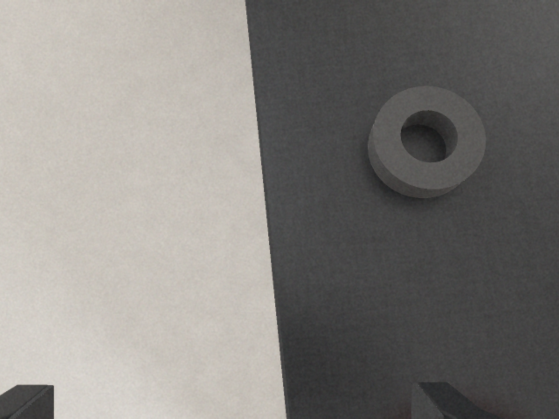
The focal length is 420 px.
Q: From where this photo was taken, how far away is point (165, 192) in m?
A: 1.204 m
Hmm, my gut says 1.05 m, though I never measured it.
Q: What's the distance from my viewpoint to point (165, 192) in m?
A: 1.204 m
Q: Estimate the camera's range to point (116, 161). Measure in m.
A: 1.233 m
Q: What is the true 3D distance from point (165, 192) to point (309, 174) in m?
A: 1.012 m
